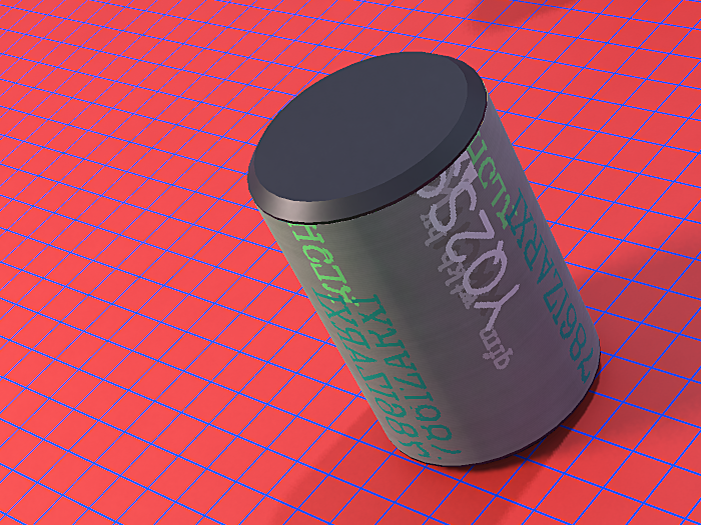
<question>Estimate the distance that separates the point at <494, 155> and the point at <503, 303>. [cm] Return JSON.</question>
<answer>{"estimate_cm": 4.4}</answer>
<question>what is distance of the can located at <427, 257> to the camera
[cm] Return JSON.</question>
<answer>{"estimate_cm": 54.4}</answer>
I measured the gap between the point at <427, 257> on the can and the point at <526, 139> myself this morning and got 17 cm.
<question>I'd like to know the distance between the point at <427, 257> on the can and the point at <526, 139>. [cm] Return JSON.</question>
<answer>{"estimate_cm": 17}</answer>
